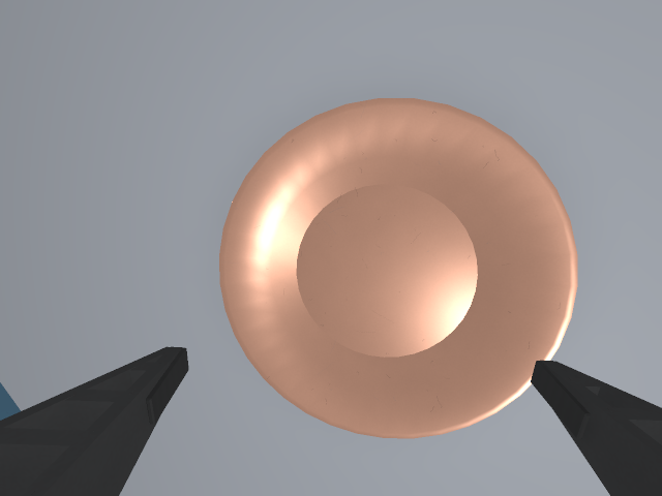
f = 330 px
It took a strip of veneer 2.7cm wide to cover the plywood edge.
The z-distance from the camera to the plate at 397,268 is 16.8cm.
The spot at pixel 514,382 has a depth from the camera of 15.3cm.
